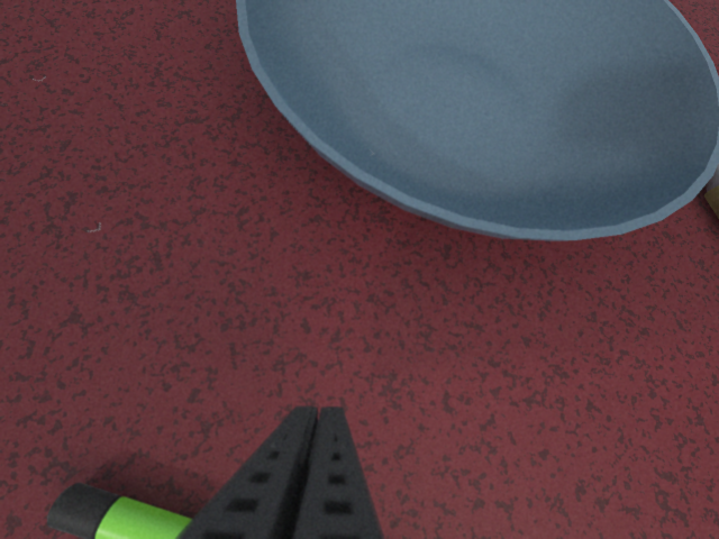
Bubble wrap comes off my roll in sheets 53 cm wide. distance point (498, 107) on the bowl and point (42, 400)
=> Around 20.8 cm.
